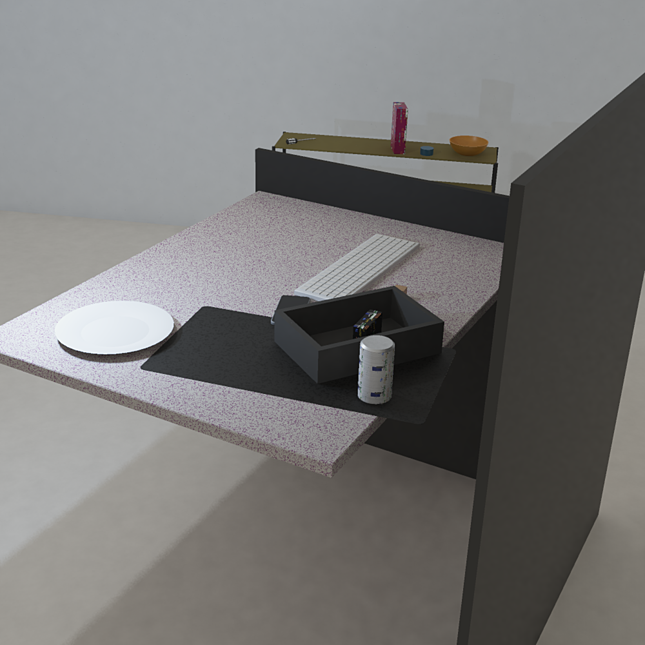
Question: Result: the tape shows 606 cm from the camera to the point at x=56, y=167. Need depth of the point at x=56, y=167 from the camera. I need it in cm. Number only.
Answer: 606

